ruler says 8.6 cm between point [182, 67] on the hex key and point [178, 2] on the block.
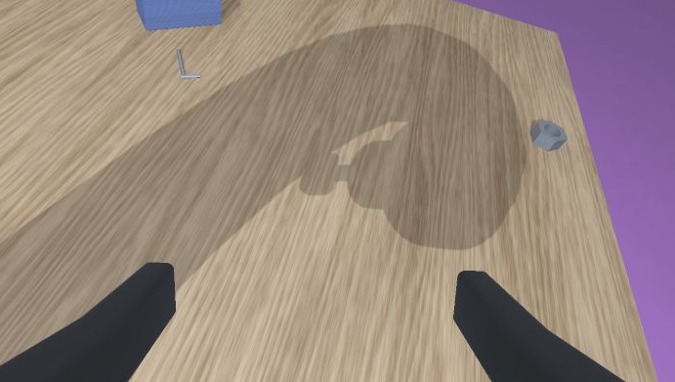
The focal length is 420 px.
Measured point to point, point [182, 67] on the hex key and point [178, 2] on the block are 8.6 cm apart.
